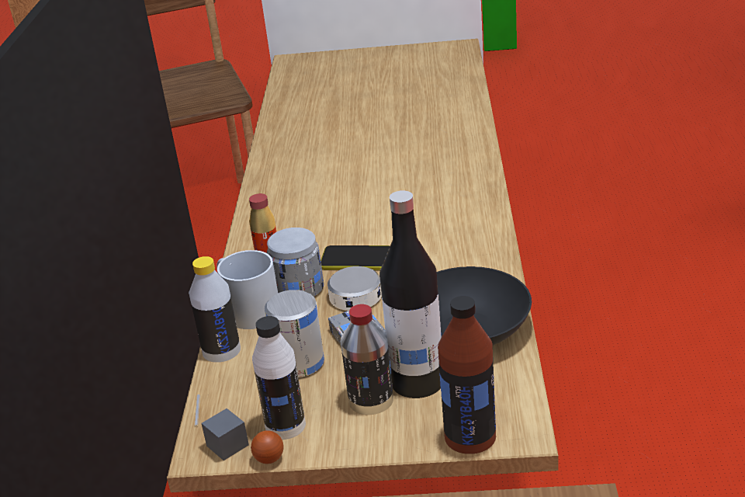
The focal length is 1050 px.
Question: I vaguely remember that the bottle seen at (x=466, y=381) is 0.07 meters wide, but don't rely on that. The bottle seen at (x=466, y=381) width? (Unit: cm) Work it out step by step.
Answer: Distance from the camera ≈ 131.3 cm
Endpoints: (440, 376), (493, 373)
Size in the image = sqrt((493 - 440)^2 + (376 - 373)^2) = 53 px
Real size = distance from the camera * size in the image / focal length = 131.3 * 53 / 1050 = 6.6 cm
